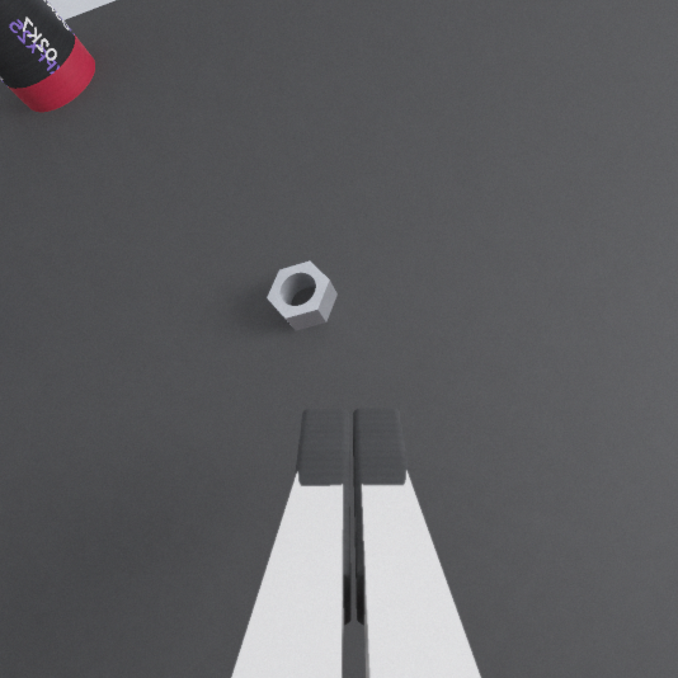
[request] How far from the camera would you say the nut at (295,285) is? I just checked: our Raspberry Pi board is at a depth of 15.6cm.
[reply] 16.7cm
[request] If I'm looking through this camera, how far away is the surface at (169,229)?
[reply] 20.1cm
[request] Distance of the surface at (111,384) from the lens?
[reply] 17.7cm
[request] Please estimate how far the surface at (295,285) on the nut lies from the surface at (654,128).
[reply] 13.1cm
